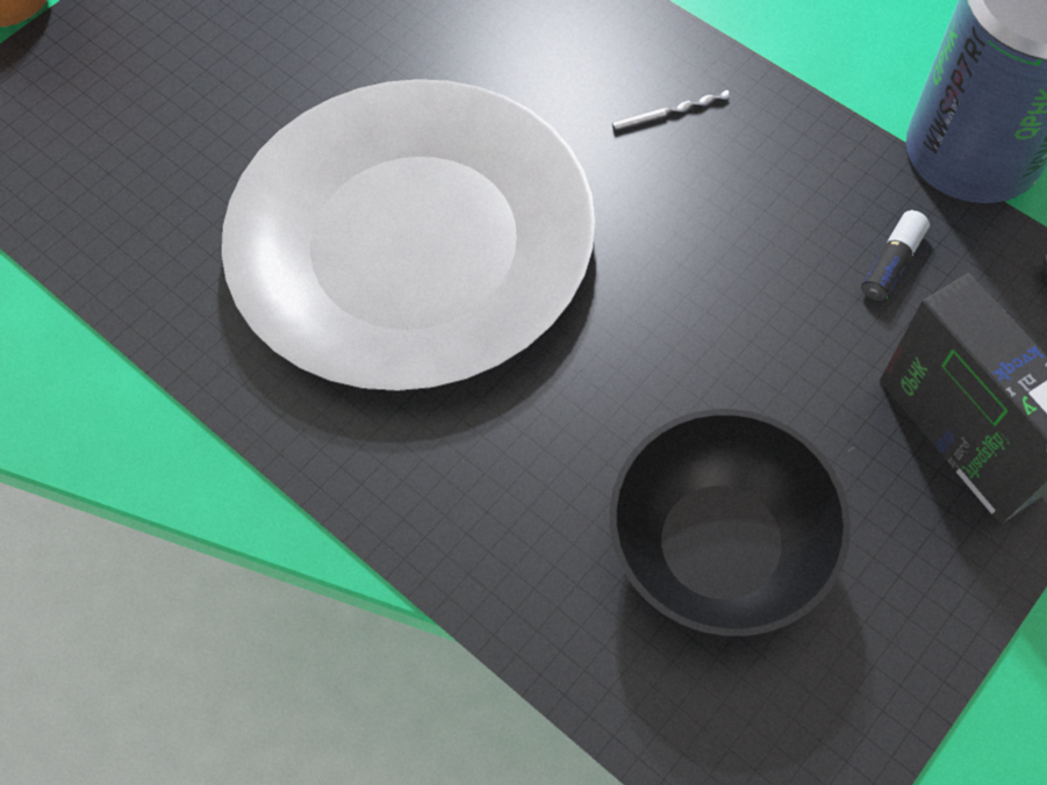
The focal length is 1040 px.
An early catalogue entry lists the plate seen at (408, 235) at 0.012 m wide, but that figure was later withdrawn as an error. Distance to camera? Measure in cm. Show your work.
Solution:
Physical size ≈ 18.6 cm
Endpoints: (227, 279), (589, 189)
Size in the image = sqrt((589 - 227)^2 + (279 - 189)^2) = 373 px
Distance = focal length * physical size / size in the image = 1040 * 18.6 / 373 = 51.9 cm
